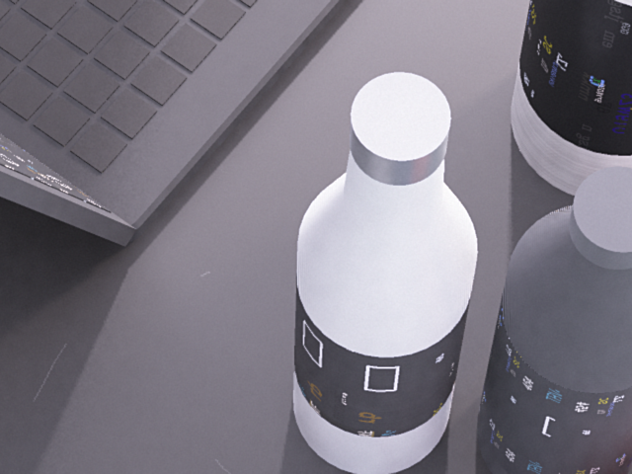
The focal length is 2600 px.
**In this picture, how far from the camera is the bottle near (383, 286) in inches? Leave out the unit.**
33

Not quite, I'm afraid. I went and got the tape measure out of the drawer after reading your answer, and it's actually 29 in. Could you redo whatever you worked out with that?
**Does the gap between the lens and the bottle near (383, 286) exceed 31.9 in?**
no

